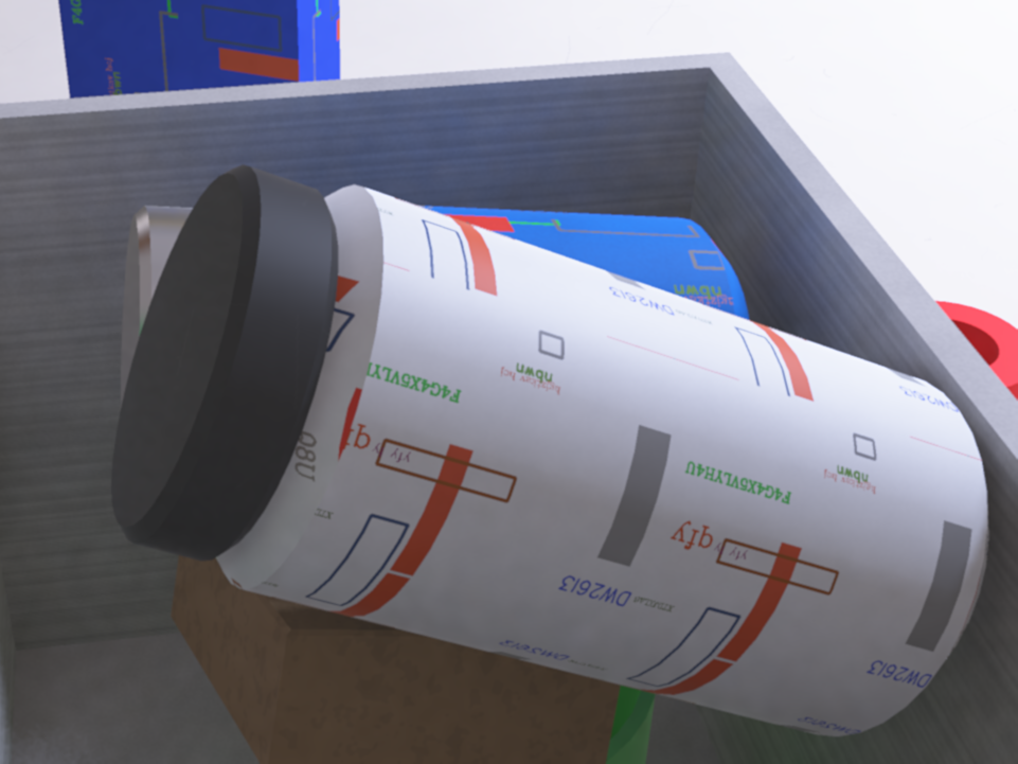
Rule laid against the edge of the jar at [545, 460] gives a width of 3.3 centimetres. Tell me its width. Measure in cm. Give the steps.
Physical span ~ 3.3 cm (given)
So the width is 3.3 cm.
